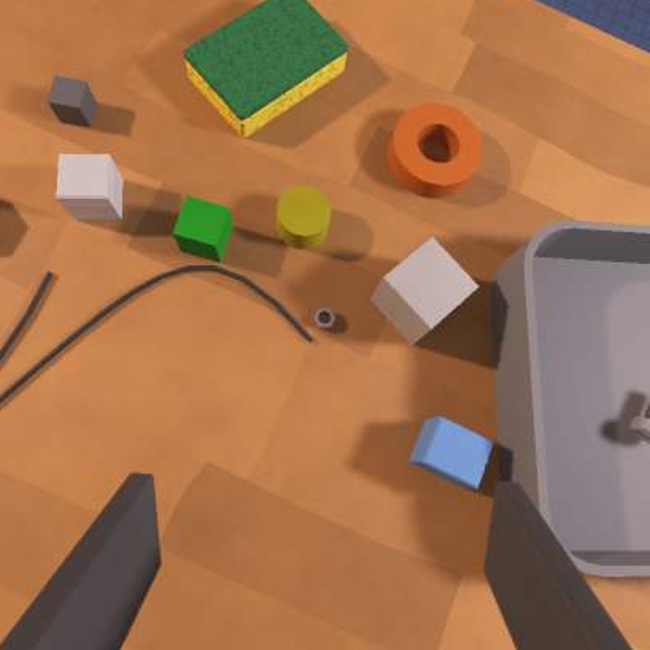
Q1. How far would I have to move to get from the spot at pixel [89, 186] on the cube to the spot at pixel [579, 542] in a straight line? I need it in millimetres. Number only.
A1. 391

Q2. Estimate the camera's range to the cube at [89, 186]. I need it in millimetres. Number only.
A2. 319

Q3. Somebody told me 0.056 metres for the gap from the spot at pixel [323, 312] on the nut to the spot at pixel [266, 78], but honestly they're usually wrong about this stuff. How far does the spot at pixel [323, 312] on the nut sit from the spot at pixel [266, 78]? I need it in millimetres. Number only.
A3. 169

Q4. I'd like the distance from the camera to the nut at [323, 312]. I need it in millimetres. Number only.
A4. 339

